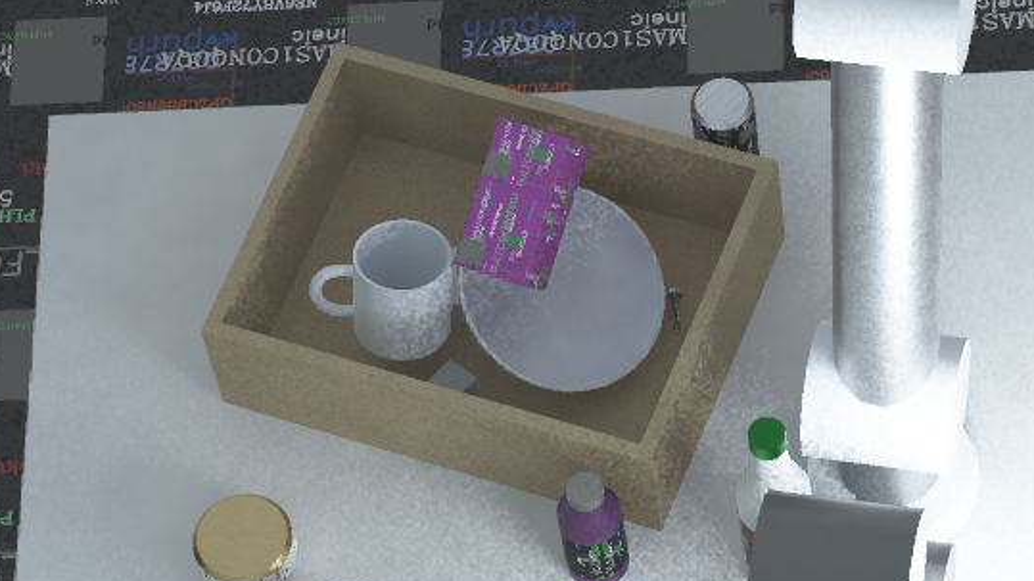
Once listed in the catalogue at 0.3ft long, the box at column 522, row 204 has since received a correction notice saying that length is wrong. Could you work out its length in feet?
0.4ft
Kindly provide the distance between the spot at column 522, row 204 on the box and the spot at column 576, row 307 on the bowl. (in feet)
0.5ft
